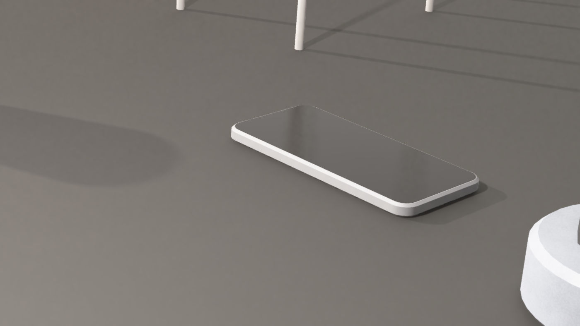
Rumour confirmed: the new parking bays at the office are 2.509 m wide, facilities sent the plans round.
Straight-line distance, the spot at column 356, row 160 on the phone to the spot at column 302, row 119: 0.066 m.
